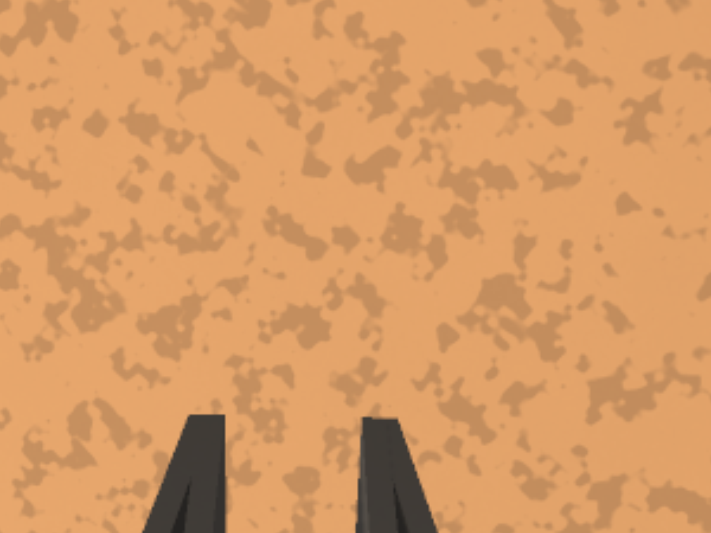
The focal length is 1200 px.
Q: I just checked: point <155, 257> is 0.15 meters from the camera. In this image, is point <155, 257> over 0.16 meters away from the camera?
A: no
